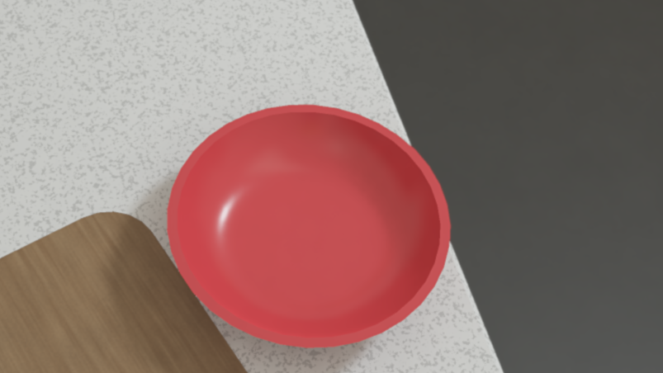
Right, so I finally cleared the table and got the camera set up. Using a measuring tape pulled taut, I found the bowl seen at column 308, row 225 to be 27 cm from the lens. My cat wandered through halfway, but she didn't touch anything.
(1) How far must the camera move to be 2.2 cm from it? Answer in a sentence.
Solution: Going by the figure you gave, it's 24.8 cm.
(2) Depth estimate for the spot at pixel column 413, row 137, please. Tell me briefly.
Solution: 94.4 cm.
